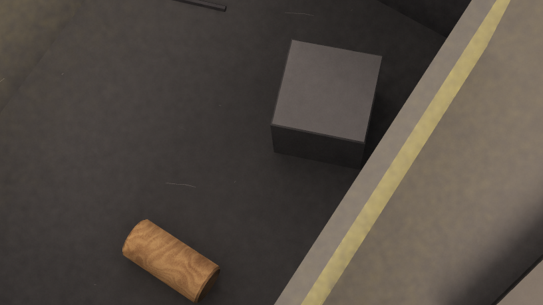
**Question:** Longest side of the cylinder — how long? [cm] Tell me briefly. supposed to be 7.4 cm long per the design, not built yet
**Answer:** Around 5.9 cm long.

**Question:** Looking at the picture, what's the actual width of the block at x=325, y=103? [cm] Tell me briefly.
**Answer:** Close to 5.5 cm.

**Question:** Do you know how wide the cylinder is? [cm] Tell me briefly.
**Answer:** Just about 2.6 cm.

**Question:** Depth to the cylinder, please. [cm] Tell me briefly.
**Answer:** 48.1 cm or so.

